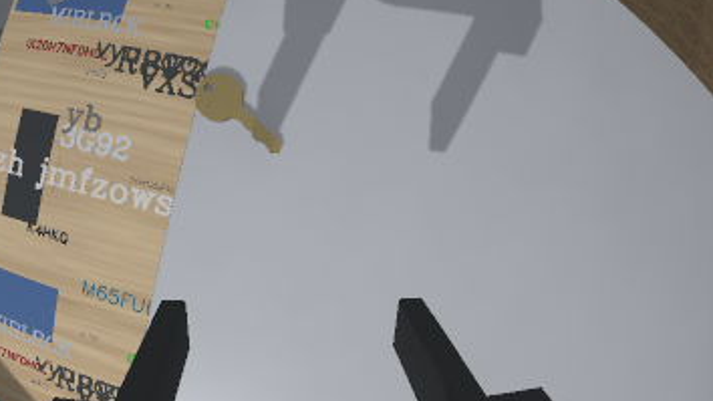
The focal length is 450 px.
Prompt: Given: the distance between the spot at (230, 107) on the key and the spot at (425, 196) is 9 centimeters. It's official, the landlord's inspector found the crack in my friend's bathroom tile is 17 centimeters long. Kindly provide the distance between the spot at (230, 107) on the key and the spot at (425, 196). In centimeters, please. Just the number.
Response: 9

